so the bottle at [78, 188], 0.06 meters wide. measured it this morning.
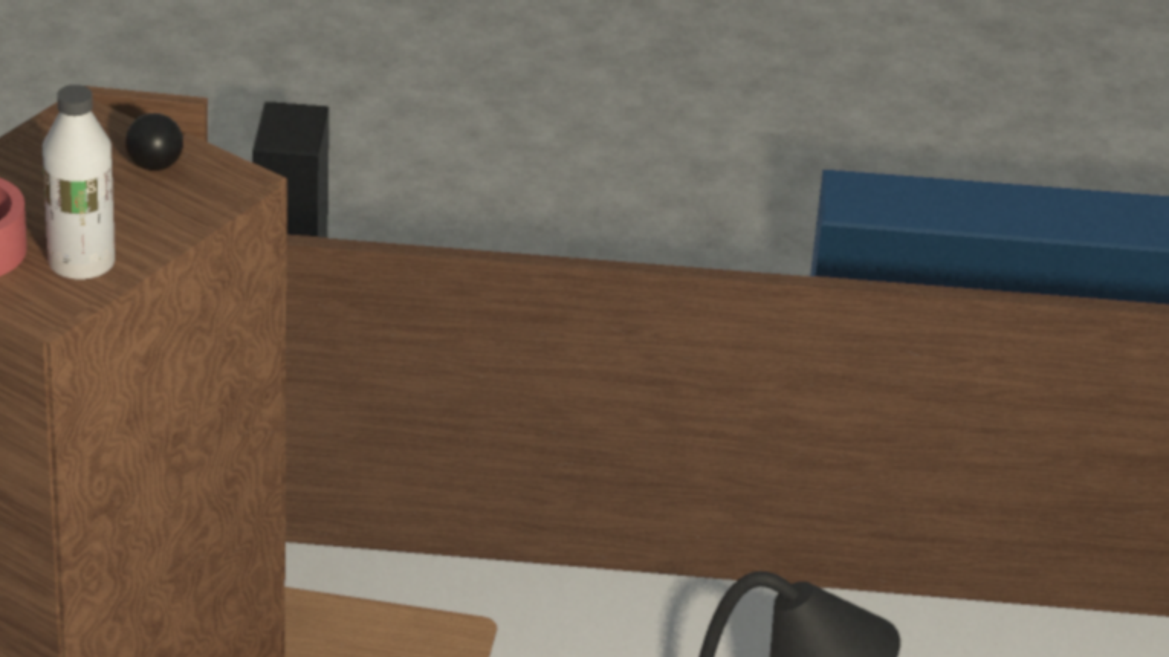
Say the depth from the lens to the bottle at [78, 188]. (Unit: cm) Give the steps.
Actual size ≈ 6.0 cm (as stated)
Edges: (45, 182), (111, 179)
Size in the image = √((111 - 45)² + (182 - 179)²) = 66 px
Focal length ≈ 3550 px
Distance from the camera = focal length × actual size / size in the image = 3550 × 6.0 / 66 = 322.7 cm
